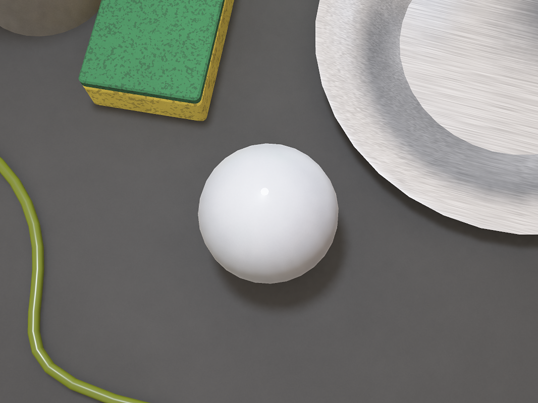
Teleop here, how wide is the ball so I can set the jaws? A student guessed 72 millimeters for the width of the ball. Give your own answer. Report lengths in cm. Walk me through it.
Distance from the camera ≈ 33.1 cm
Edges: (210, 252), (325, 175)
Size in pixels = √((325 - 210)² + (252 - 175)²) = 138 px
Focal length ≈ 720 px
Real size = distance from the camera × size in pixels / focal length = 33.1 × 138 / 720 = 6.3 cm
